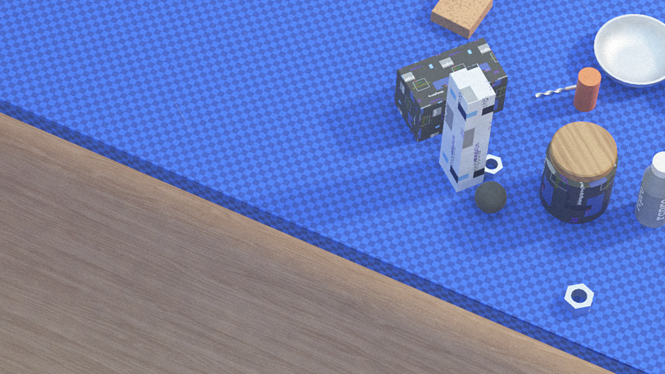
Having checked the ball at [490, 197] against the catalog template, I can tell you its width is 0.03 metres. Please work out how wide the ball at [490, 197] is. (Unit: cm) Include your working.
Actual size = 3.0 cm (given)
No estimate is needed, so the answer is 3.0 cm.
